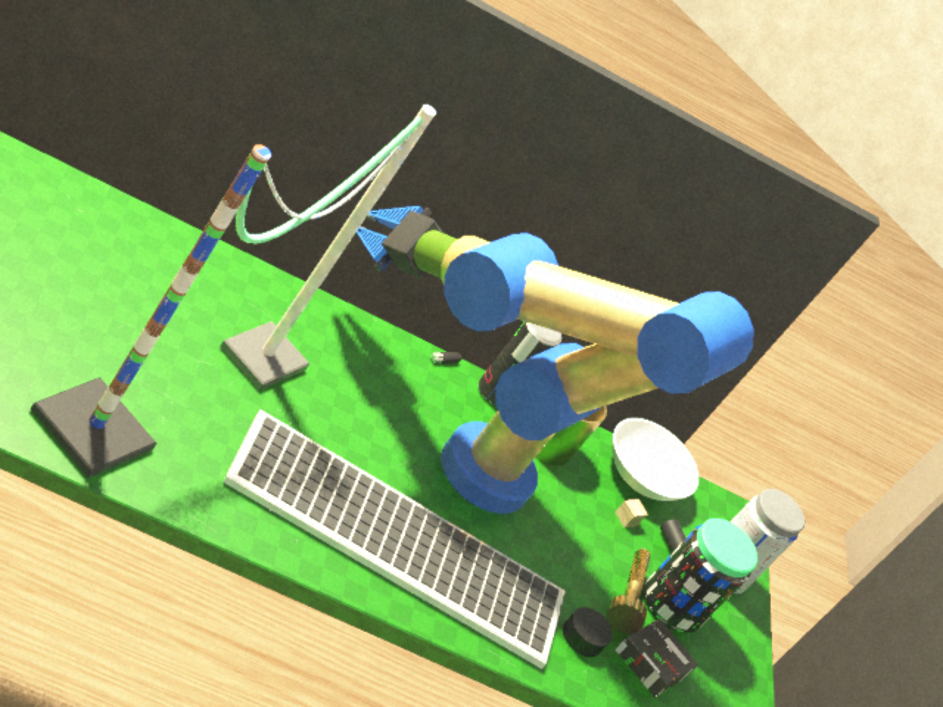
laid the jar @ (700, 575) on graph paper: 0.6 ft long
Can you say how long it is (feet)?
0.6

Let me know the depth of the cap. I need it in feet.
9.7

